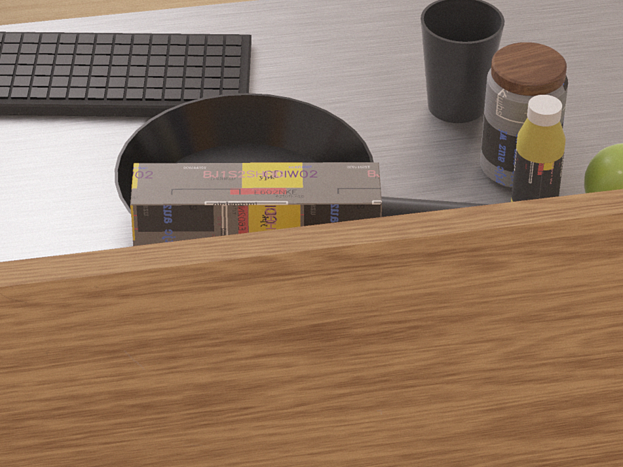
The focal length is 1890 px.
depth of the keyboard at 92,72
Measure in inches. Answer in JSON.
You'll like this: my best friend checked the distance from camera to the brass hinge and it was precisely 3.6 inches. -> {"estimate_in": 75}
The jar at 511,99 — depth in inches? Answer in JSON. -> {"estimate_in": 68}
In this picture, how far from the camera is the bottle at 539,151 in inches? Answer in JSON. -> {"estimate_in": 66.9}
